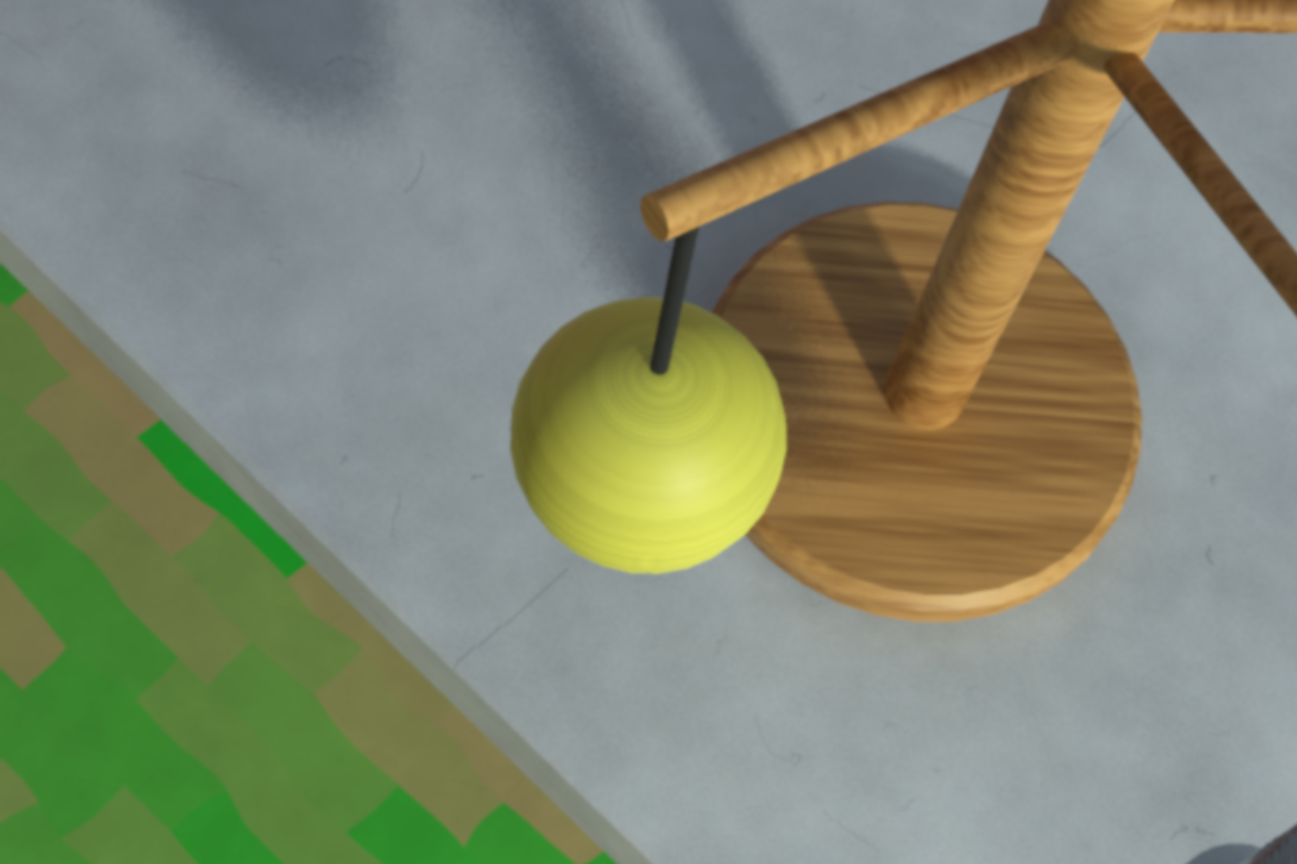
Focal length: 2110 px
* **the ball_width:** 0.055 m.
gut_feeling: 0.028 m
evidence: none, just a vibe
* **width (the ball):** 0.055 m.
